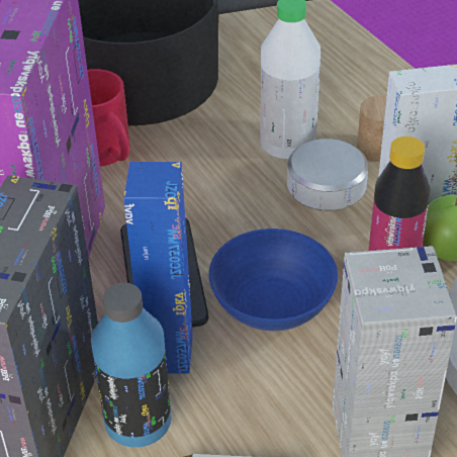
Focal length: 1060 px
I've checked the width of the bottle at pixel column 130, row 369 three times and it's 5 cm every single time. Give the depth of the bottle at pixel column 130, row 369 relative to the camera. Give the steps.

Real span = 5.0 cm (as stated)
Edge pixels: (95, 369), (166, 361)
Span in the image = √((166 - 95)² + (369 - 361)²) = 71 px
Distance from the camera = focal length · real span / span in the image = 1060 · 5.0 / 71 = 74.6 cm
